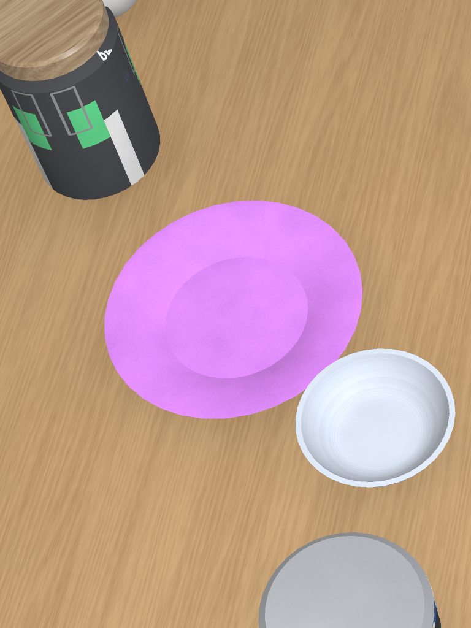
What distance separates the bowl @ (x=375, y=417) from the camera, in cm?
92.4 cm
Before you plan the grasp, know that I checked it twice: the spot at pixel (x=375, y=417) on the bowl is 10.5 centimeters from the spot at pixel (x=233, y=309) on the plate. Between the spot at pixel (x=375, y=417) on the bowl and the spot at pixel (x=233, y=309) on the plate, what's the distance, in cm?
10.5 cm
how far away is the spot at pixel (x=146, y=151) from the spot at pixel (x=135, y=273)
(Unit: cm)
8 cm
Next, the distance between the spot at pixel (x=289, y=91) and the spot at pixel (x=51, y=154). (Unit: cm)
14.6 cm
